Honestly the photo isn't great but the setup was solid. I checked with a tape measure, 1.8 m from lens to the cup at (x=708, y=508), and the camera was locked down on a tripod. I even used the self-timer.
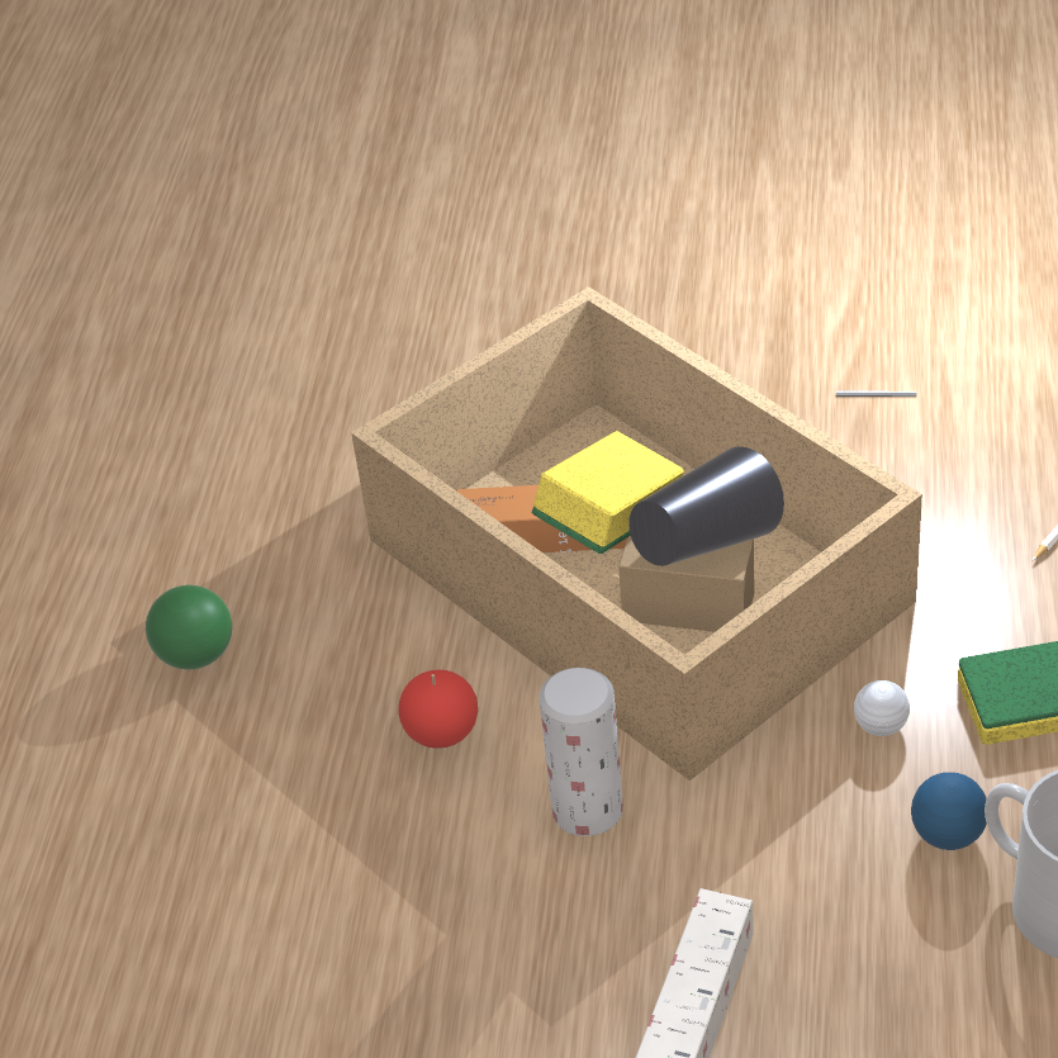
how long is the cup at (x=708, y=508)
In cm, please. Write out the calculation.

Depth = 180.0 cm (as stated)
Opposite edges: (641, 555), (775, 475)
Apparent span = √((775 - 641)² + (555 - 475)²) = 156 px
Focal length ≈ 2300 px
True span = depth · apparent span / focal length = 180.0 · 156 / 2300 = 12.2 cm
